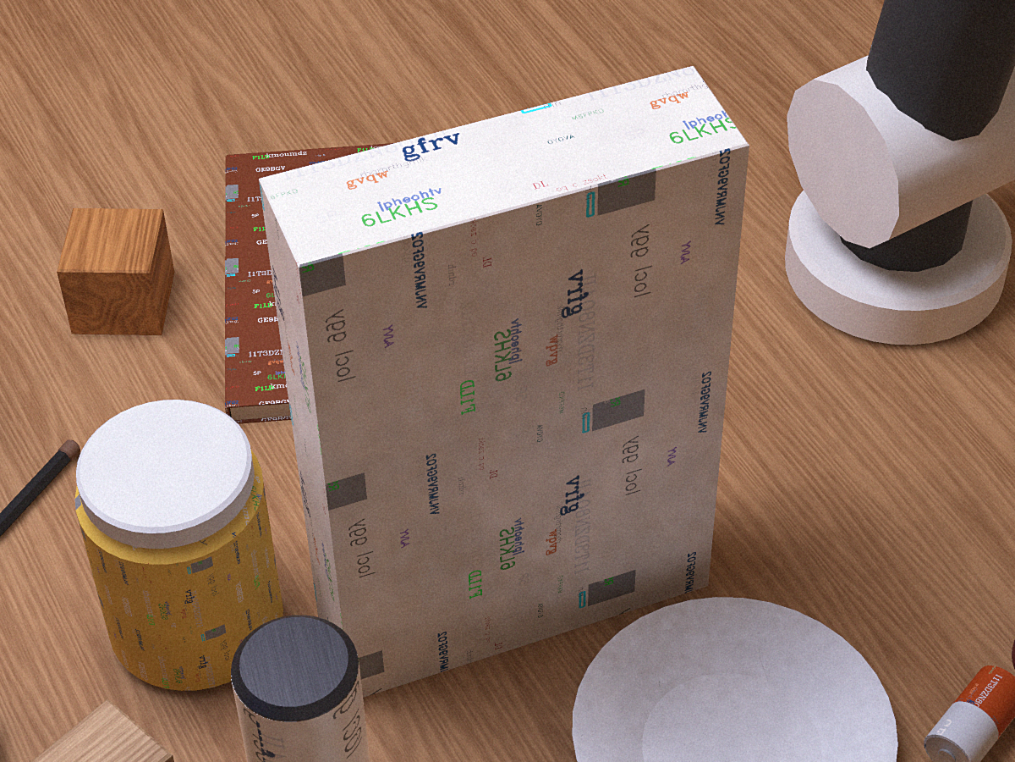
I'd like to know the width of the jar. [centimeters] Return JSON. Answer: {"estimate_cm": 8.4}
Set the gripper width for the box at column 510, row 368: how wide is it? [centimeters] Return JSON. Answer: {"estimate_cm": 19.9}
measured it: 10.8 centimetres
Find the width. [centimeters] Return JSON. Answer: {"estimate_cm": 10.8}
